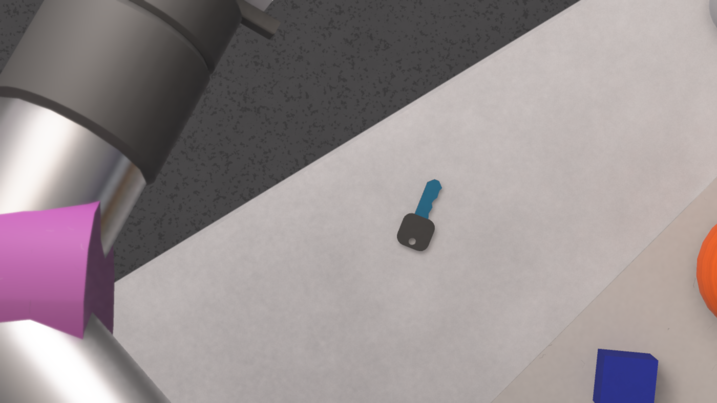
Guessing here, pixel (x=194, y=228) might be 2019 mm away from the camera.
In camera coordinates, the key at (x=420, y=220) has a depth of 1030 mm.
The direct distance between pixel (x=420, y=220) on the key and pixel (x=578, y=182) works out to 90 mm.
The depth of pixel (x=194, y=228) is 1732 mm.
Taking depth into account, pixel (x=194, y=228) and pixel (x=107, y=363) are 1118 mm apart.
